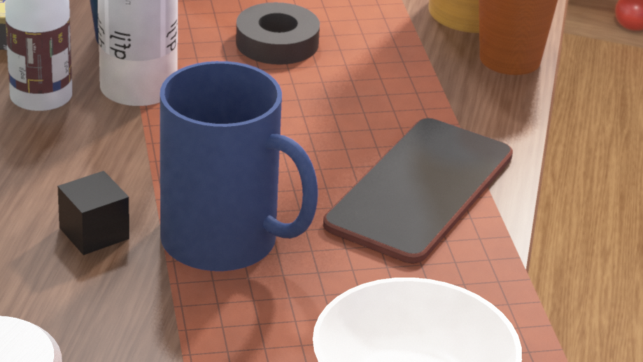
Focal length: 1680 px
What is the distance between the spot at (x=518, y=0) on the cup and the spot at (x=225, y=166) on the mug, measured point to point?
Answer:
13.1 inches
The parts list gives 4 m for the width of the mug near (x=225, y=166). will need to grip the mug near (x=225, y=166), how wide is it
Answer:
Roughly 4 inches. The 4 m figure must have the wrong number or unit.
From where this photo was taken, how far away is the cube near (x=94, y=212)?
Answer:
43.5 inches
